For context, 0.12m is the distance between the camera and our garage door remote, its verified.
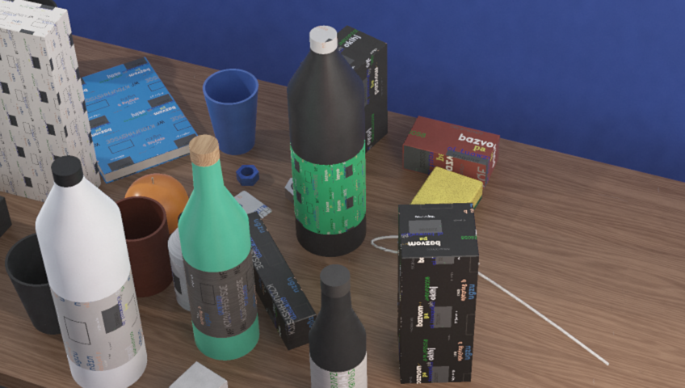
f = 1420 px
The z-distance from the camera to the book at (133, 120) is 1.91m.
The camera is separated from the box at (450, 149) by 1.81m.
